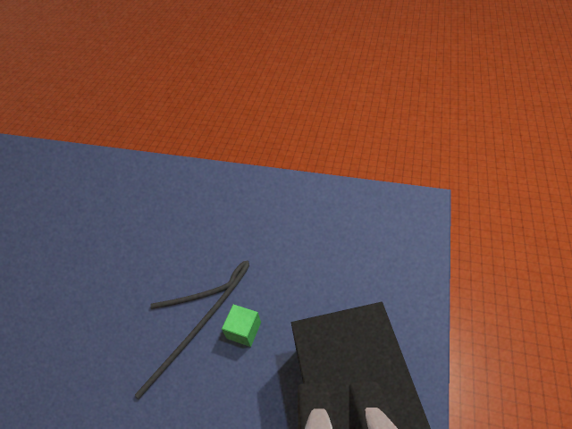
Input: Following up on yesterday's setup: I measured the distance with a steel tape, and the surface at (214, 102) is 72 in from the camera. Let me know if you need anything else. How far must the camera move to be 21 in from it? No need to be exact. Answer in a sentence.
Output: That comes to 51 in.
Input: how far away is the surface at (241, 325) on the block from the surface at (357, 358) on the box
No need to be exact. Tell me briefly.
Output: Straight line: 5 in.
